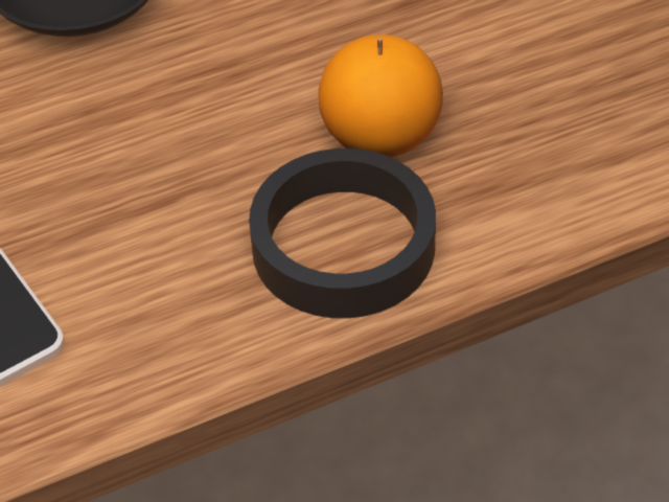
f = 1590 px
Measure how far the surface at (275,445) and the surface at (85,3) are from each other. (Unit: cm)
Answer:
95 centimetres
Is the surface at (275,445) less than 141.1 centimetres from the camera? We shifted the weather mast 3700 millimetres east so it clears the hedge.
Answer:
no
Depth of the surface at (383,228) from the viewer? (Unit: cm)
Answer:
82.7 centimetres
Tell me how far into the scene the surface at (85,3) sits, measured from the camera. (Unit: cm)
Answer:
94.3 centimetres
